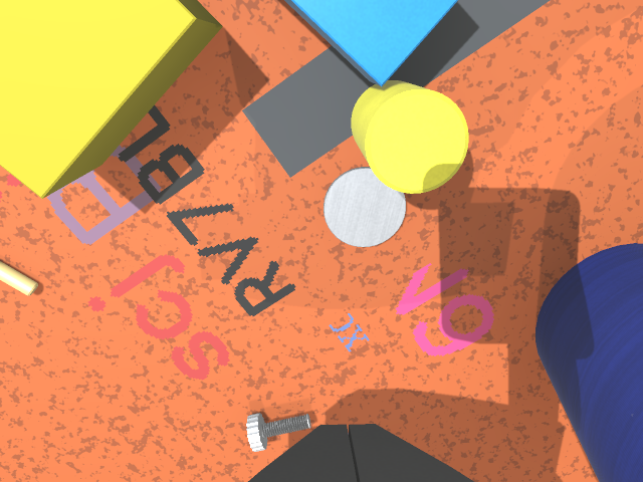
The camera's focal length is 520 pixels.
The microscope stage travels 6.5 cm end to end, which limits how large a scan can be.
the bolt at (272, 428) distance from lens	17 cm.
